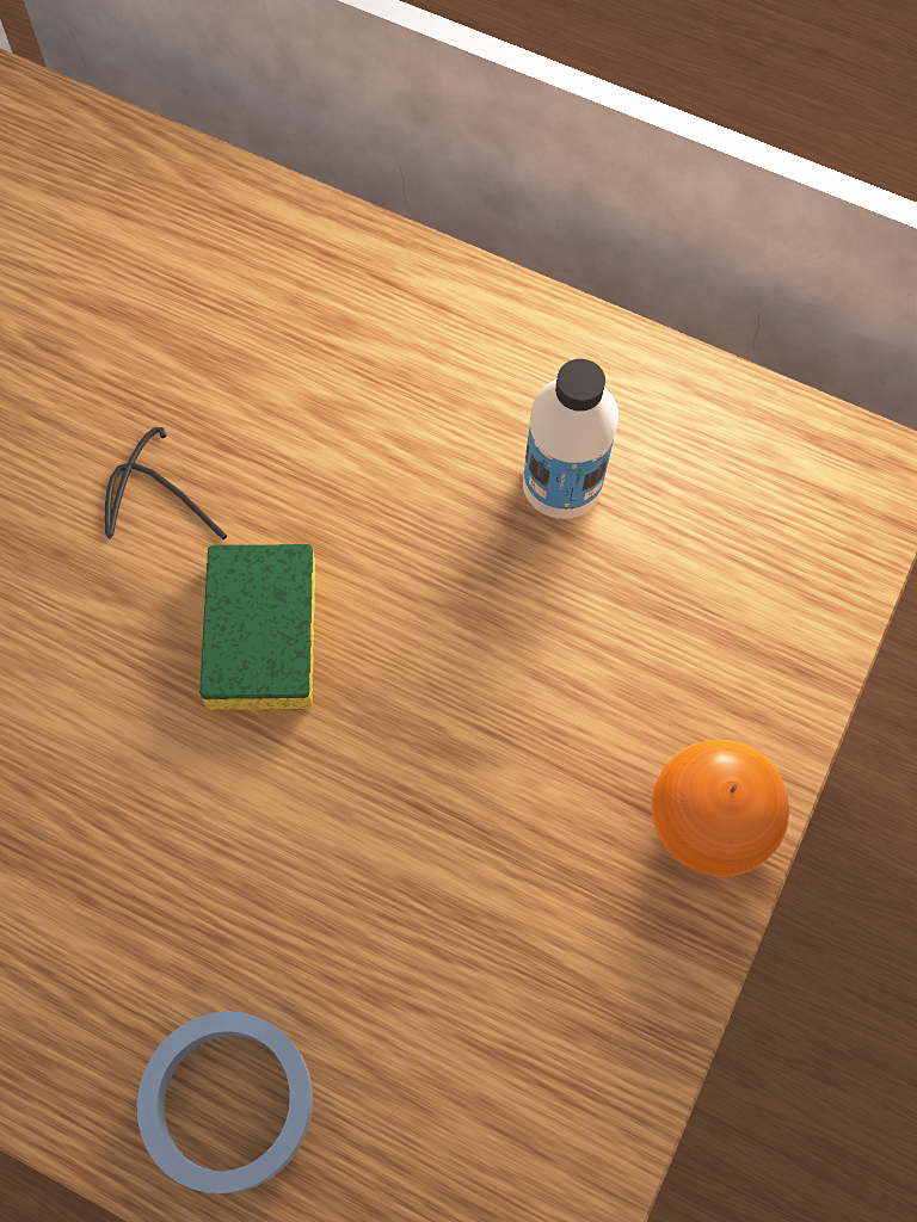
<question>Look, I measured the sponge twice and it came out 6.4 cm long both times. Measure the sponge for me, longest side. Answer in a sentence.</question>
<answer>It's 6.4 cm.</answer>
